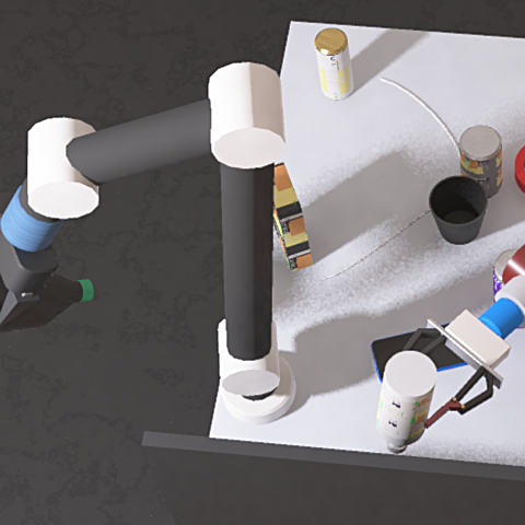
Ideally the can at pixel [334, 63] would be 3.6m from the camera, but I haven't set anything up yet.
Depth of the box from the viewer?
2.72m
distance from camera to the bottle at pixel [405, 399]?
2.32m
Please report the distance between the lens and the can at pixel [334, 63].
2.91m
